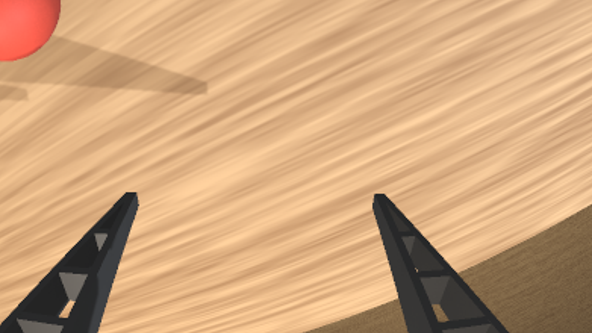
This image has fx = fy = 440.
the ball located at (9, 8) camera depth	158 millimeters.
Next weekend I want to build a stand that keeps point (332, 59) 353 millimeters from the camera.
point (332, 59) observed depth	244 millimeters.
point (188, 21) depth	223 millimeters.
